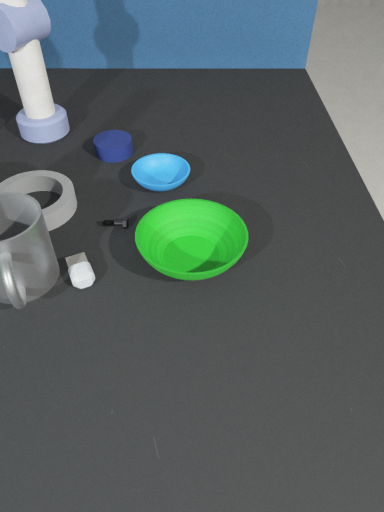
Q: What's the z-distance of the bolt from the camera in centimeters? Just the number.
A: 51.7
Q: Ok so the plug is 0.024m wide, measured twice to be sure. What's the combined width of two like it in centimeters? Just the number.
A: 4.8
